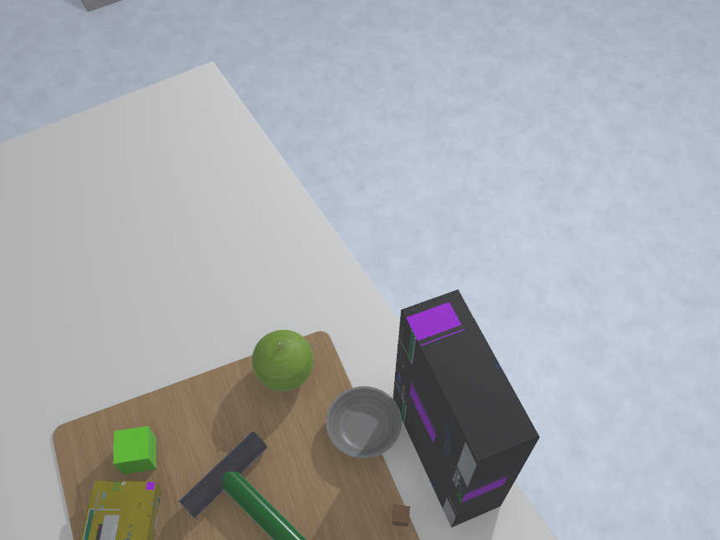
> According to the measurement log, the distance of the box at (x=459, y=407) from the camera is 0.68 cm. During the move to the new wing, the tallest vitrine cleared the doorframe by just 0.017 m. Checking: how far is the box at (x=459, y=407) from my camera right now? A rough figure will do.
That 0.68 cm doesn't fit this picture. I'd estimate 0.68 m.
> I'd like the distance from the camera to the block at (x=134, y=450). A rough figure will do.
roughly 0.85 m
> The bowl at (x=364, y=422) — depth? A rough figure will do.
roughly 0.91 m
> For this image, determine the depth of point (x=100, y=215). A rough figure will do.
roughly 1.08 m
